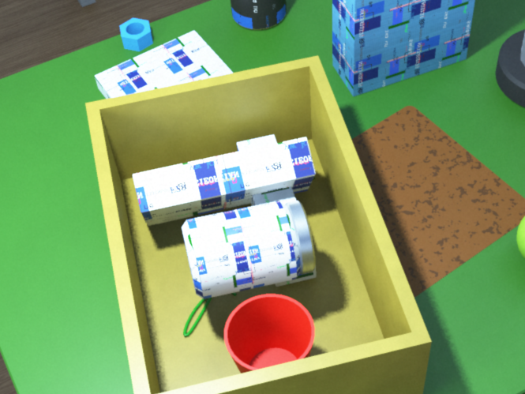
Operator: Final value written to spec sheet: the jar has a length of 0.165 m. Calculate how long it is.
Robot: 0.165 m
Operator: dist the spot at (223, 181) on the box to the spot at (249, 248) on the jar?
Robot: around 0.168 m
